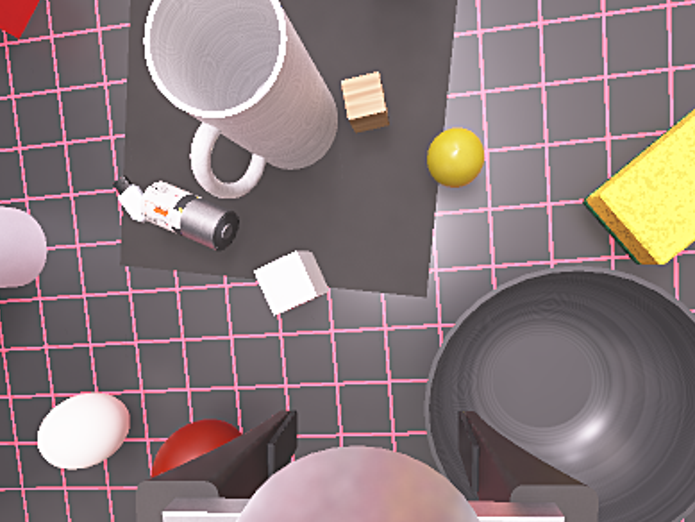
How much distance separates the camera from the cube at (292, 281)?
Approximately 0.264 meters.

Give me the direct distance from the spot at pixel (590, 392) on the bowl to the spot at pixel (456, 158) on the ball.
I'd say 0.199 meters.

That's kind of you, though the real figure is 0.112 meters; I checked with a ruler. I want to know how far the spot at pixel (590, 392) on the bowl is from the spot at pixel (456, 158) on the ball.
That's given as 0.112 meters.

